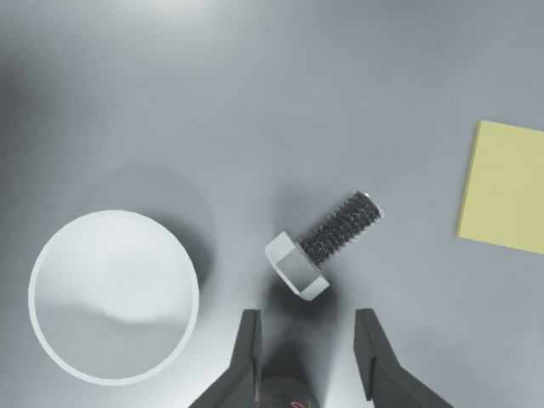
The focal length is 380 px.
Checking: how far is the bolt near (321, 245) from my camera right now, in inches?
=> 7.5
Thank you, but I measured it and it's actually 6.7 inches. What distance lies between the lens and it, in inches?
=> 6.7
